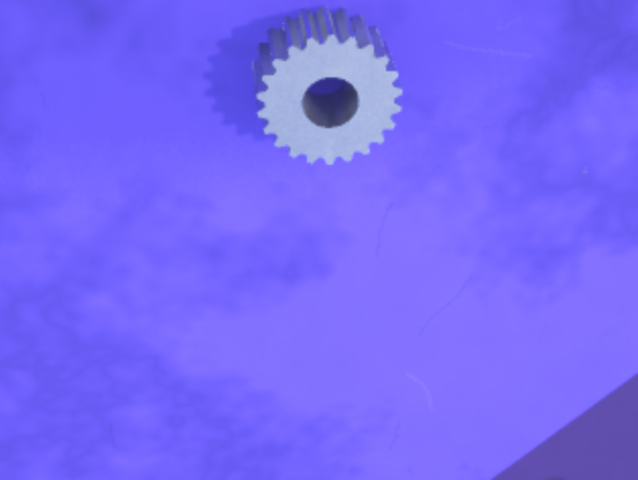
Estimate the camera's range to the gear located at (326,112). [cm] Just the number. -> 19.4
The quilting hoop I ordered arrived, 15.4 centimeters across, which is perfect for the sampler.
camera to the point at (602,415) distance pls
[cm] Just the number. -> 27.8
